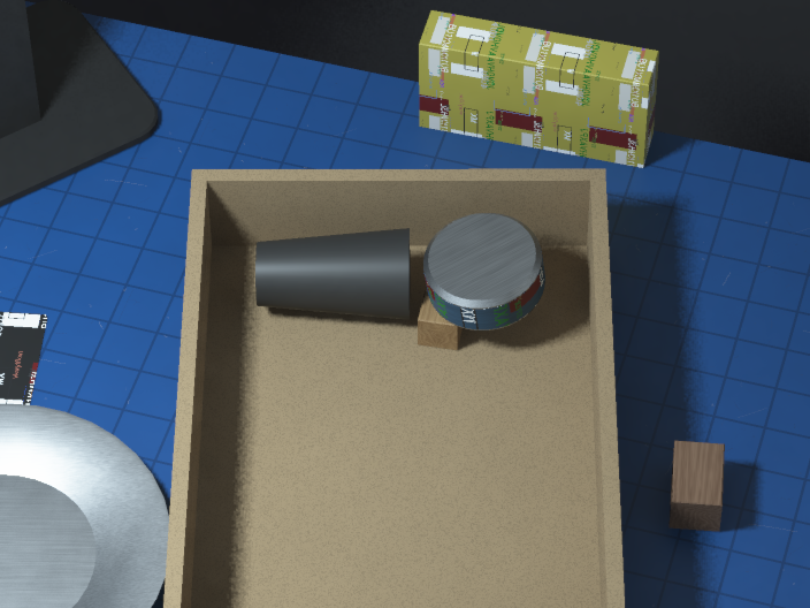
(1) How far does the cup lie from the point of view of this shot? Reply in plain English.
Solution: The camera is separated from the cup by 2.36 metres.
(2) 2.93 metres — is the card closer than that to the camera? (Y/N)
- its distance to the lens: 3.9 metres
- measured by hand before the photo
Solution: N
